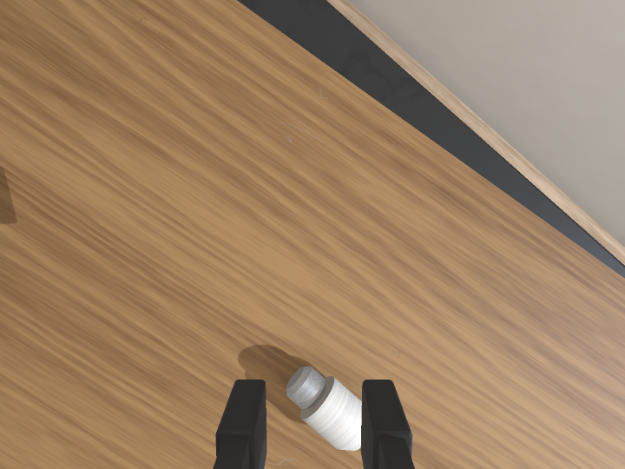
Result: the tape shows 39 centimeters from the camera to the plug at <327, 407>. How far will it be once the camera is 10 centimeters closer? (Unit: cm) That comes to 29 centimeters.
